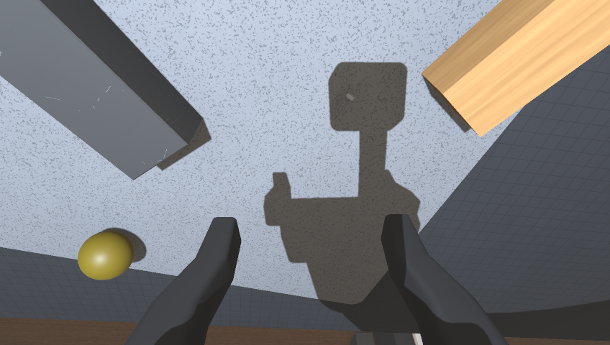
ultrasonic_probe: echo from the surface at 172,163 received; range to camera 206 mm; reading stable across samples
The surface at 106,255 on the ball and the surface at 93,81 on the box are 138 mm apart.
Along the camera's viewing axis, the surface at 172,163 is 206 mm out.
